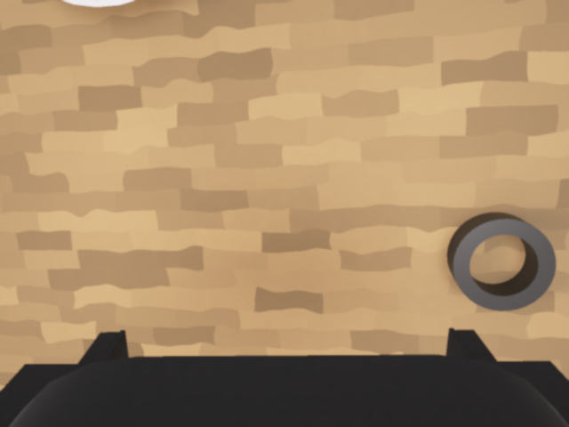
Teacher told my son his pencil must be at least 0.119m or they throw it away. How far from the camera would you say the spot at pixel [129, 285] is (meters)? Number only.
0.286
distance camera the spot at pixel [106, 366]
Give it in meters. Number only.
0.075
